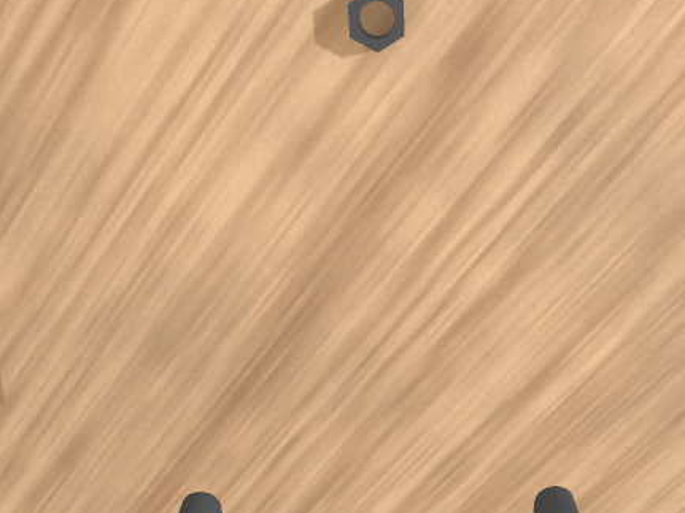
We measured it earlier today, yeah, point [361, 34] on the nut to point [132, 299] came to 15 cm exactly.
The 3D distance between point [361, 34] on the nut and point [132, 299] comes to 15 cm.
